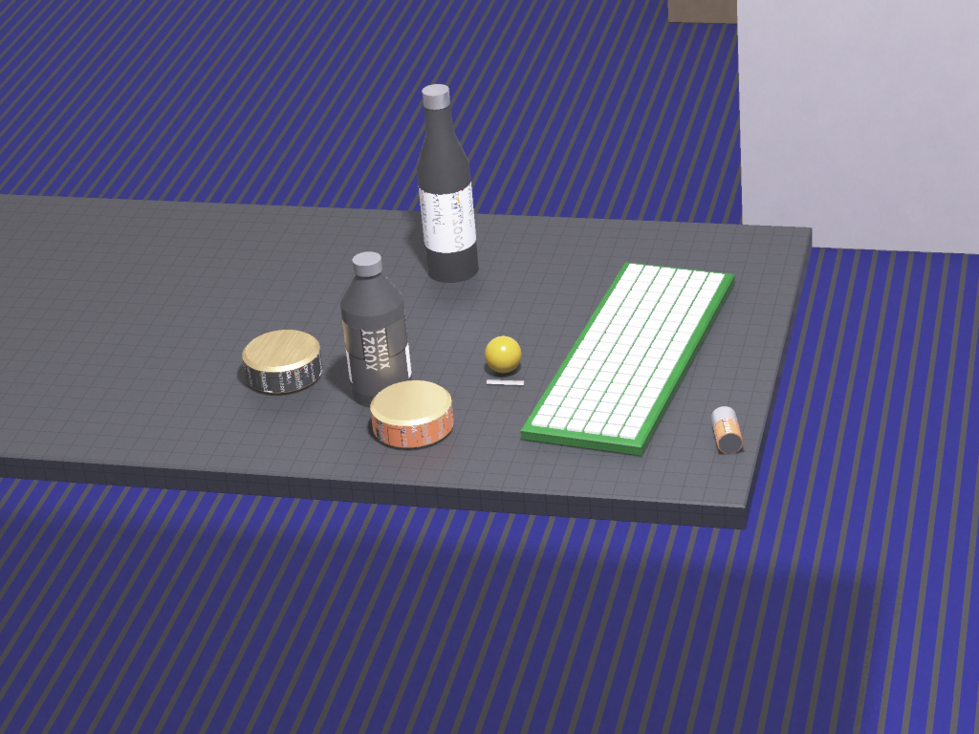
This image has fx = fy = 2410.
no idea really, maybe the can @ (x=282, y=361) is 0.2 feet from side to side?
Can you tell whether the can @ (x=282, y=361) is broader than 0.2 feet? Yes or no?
Yes.
